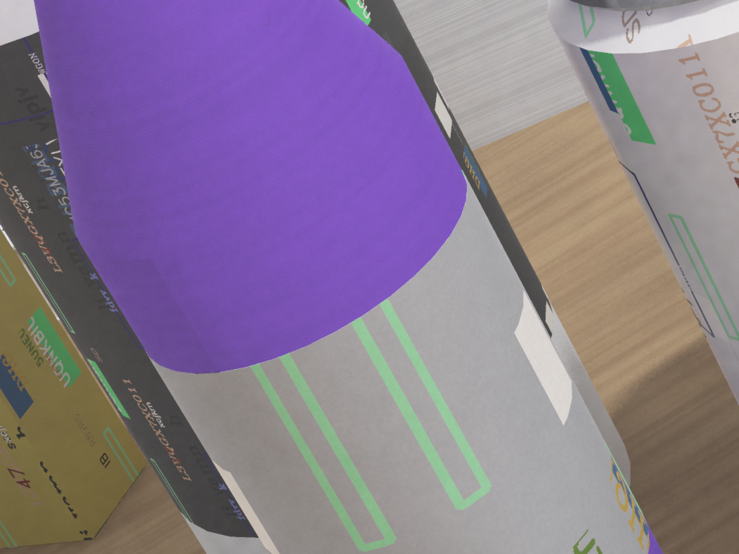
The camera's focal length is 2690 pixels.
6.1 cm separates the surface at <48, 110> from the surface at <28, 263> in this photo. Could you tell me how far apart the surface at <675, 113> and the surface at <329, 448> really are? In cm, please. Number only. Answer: 10.9
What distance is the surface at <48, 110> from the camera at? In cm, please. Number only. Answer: 61.9
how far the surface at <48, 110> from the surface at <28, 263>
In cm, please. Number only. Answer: 6.1
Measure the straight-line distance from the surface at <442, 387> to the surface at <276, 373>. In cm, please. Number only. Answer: 3.5
